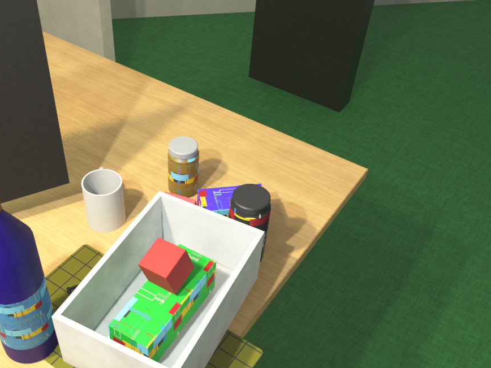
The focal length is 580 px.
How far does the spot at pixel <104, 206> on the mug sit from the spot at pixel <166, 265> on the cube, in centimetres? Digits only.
23.8
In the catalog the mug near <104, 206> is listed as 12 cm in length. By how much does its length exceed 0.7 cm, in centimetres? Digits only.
11.3
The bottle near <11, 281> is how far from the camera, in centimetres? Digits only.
76.2
